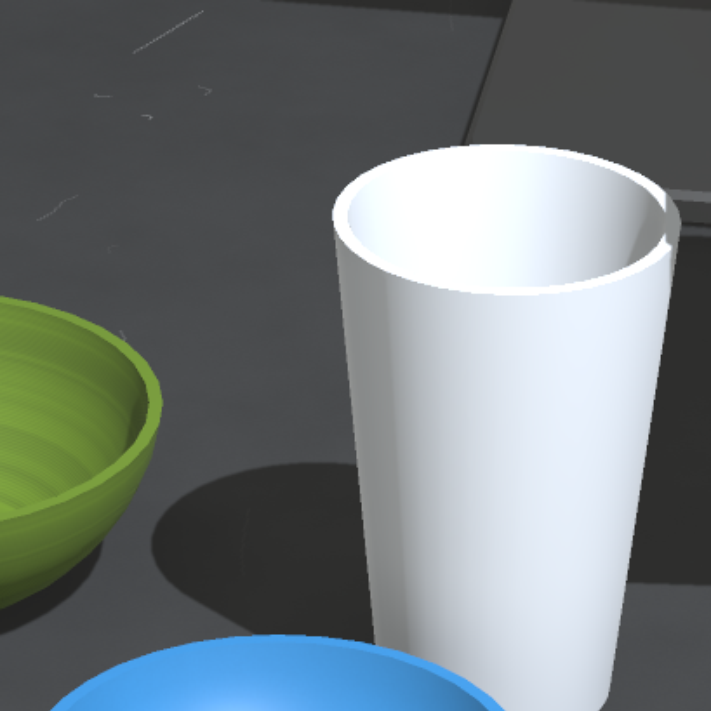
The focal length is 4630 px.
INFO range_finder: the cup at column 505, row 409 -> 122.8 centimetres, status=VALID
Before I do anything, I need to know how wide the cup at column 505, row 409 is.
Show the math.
Depth ~ 122.8 cm, as given
Endpoints: (354, 415), (644, 460)
Size in the image = sqrt((644 - 354)**2 + (460 - 415)**2) = 293 px
Real size = depth * size in the image / focal length = 122.8 * 293 / 4630 = 7.8 cm
